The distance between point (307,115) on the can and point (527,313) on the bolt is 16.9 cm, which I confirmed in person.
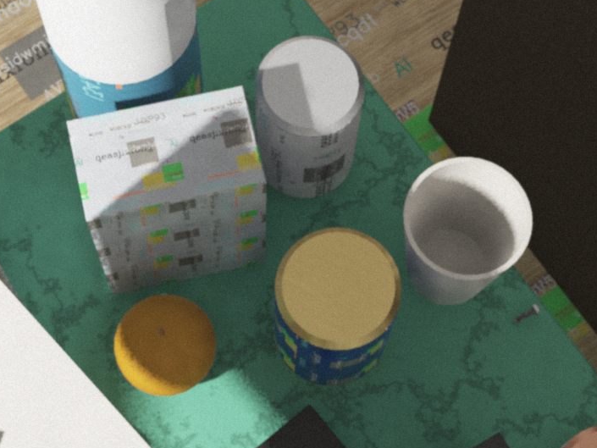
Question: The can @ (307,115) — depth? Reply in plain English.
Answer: Seen from the camera, the can @ (307,115) lies at a depth of 71.7 cm.

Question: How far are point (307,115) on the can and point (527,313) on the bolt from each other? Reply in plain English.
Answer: A string stretched from point (307,115) on the can to point (527,313) on the bolt would measure 16.9 cm.

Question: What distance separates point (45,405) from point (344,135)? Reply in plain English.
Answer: The Euclidean distance from point (45,405) to point (344,135) measures 25.3 cm.

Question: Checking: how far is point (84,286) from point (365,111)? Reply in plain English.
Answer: From point (84,286) to point (365,111) it is 18.2 cm.

